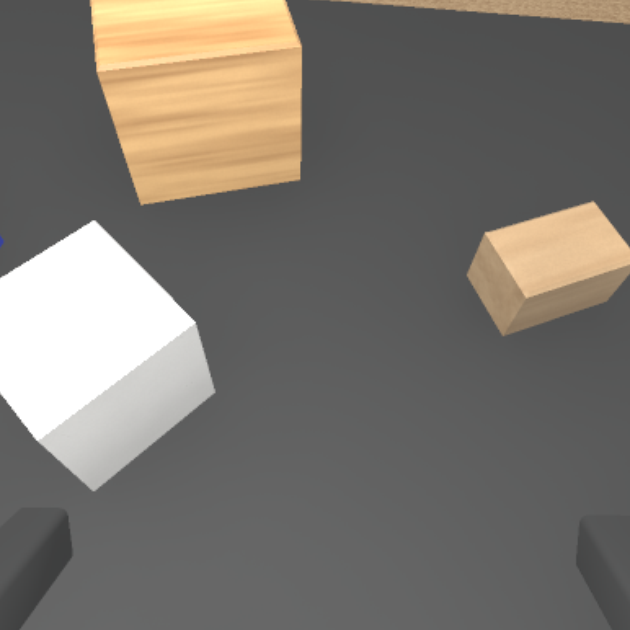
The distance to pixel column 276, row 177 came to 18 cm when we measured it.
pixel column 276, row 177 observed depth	18 cm
